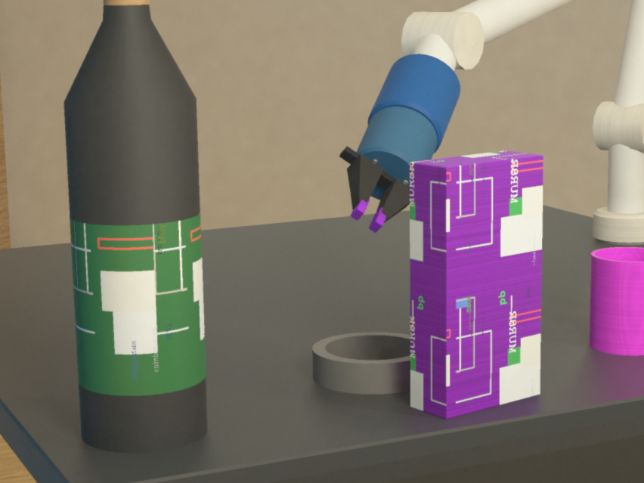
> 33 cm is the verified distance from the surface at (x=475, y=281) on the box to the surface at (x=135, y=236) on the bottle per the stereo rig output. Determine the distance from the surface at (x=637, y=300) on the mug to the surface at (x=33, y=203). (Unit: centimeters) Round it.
589 cm.
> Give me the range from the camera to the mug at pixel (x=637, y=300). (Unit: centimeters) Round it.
154 cm.
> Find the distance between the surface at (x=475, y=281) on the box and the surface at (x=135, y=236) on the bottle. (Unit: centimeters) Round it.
33 cm.
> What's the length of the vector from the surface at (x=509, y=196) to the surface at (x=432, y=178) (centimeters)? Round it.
9 cm.
